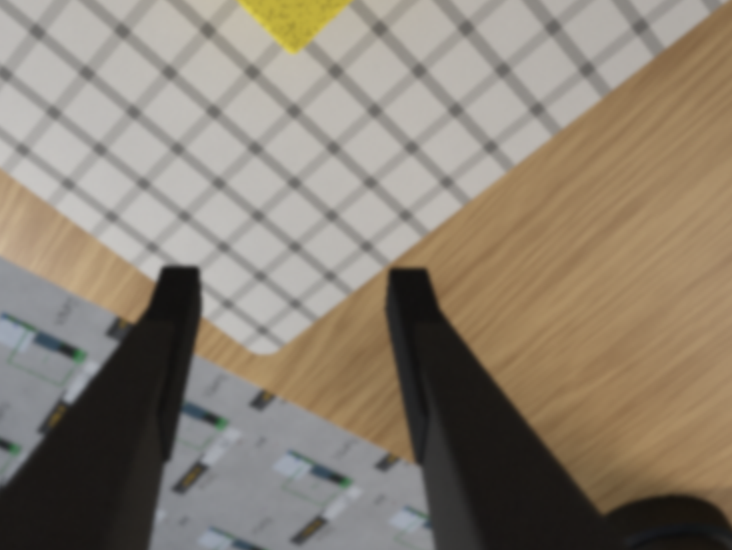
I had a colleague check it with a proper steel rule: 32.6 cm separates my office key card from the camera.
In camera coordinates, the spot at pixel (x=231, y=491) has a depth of 168.9 cm.
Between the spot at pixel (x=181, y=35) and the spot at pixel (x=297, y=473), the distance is 156.5 cm.
